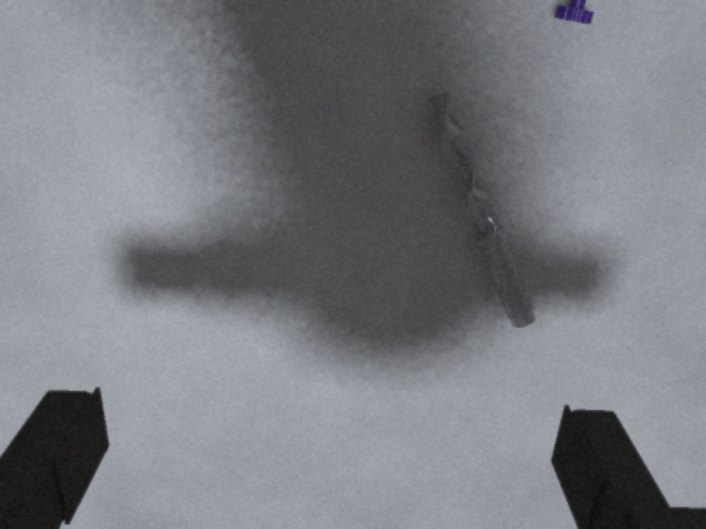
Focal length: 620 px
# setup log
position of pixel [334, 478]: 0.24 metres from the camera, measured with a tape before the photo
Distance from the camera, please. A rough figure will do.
0.24 metres.
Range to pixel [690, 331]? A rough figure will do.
0.22 metres.
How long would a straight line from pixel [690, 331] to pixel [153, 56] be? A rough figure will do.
0.2 metres.
